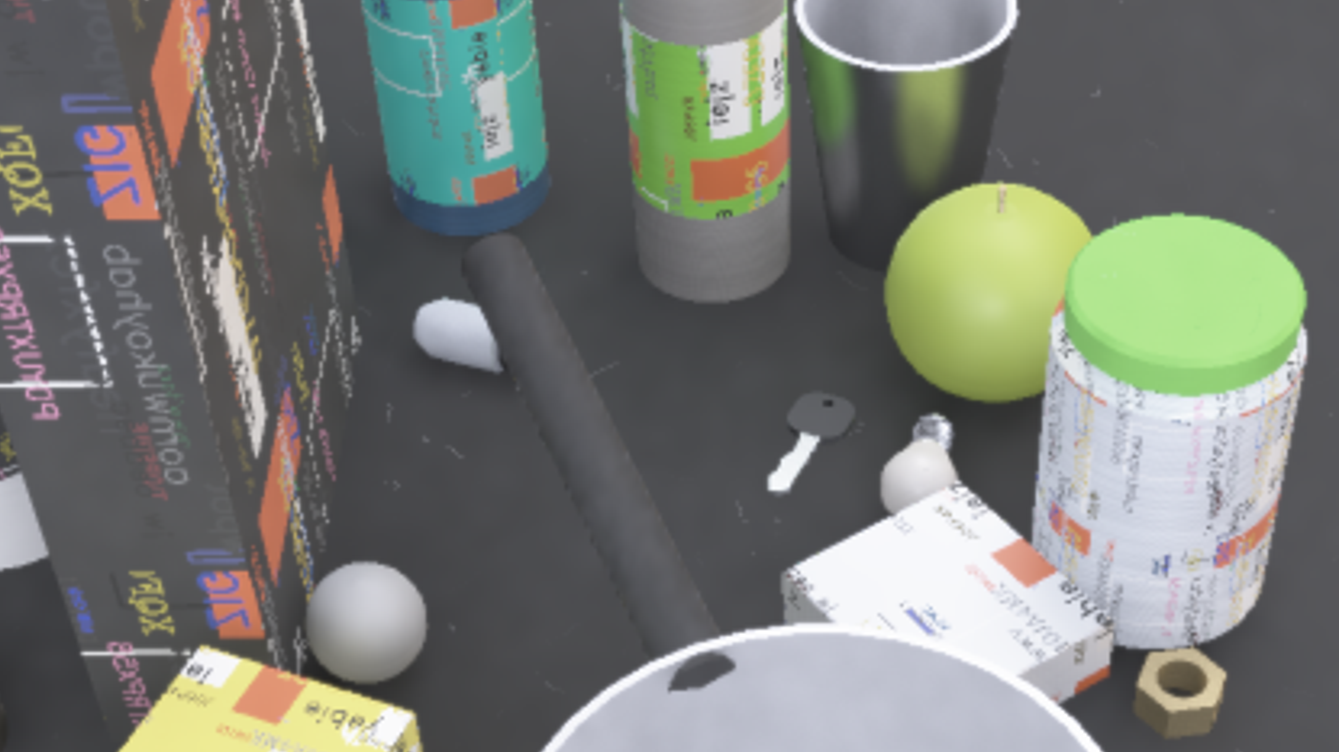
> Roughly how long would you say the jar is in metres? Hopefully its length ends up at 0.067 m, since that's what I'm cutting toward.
0.141
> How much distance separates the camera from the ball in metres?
0.784
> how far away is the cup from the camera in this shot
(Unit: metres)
0.88
